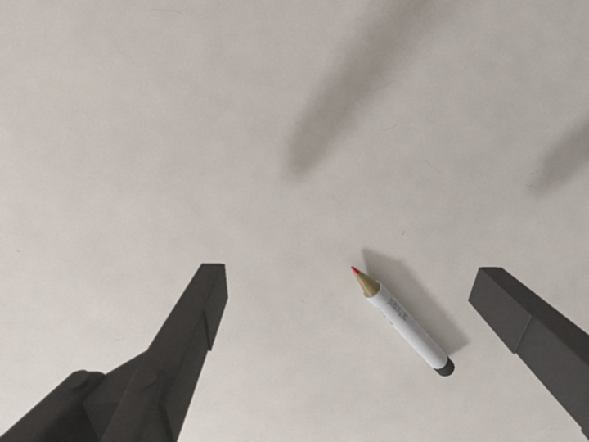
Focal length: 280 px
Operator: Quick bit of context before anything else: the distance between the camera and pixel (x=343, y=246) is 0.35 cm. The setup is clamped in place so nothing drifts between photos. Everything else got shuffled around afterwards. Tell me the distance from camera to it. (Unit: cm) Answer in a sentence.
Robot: About 14 cm, going by the photo. Is 0.35 cm a typo?
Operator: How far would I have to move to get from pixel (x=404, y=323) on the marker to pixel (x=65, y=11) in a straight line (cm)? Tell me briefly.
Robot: About 20 cm apart.
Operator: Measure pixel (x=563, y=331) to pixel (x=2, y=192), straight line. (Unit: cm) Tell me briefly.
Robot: roughly 23 cm
